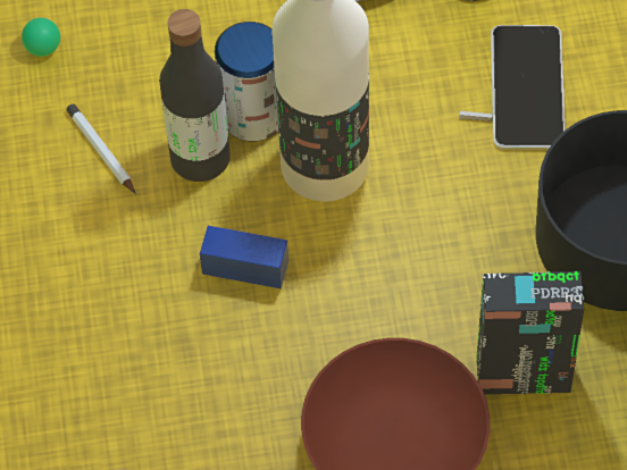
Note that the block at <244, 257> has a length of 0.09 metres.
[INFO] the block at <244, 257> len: 0.09 metres.
